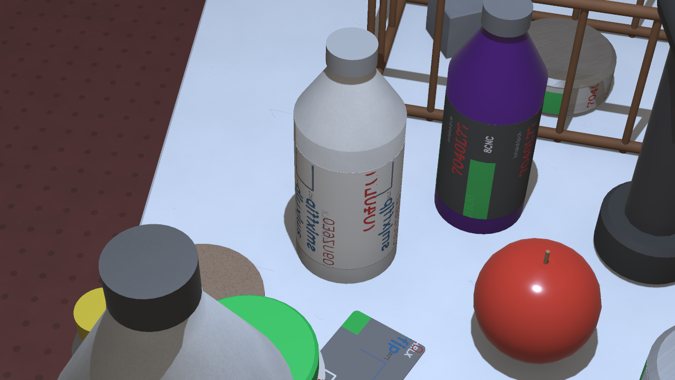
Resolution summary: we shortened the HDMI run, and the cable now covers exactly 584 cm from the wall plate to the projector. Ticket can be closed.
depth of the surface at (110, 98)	200 cm
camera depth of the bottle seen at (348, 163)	65 cm
